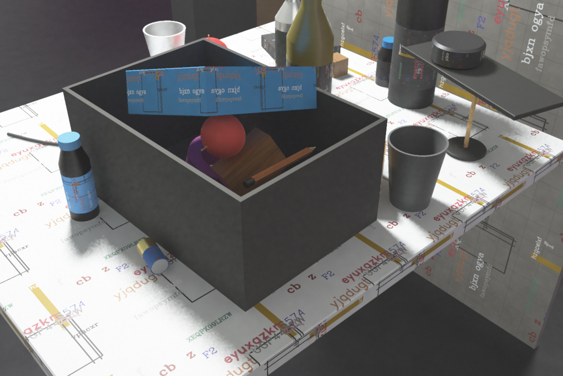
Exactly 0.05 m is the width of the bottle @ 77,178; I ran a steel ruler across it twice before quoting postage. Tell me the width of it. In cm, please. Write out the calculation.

Actual size ≈ 5.0 cm (as stated)
No estimate is needed, so the answer is 5.0 cm.
